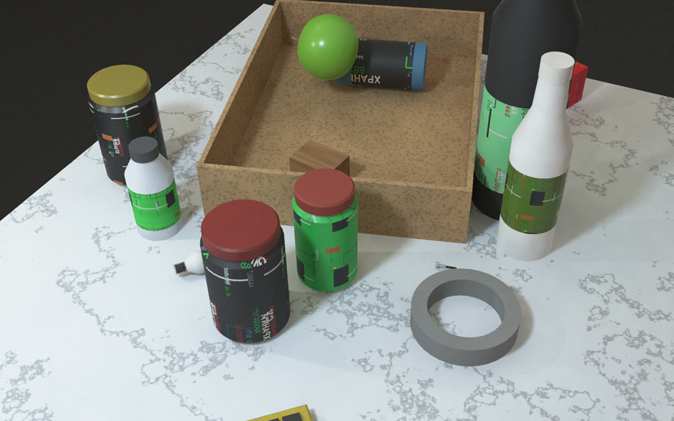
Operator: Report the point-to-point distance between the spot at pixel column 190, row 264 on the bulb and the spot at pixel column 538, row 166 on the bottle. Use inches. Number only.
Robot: 14.6
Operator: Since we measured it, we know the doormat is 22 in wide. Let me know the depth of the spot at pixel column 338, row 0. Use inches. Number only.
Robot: 115.4
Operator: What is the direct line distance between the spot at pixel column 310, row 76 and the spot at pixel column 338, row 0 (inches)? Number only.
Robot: 73.2
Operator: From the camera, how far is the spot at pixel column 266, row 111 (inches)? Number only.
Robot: 43.1
